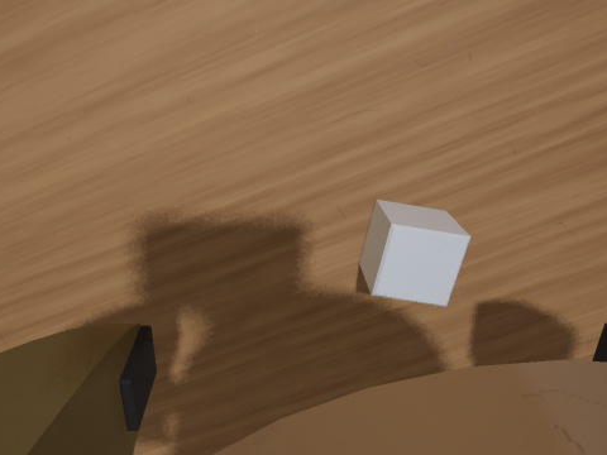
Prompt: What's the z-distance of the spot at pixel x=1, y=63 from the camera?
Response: roughly 13.3 centimetres

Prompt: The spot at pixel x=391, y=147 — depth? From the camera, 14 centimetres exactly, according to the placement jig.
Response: 14 centimetres

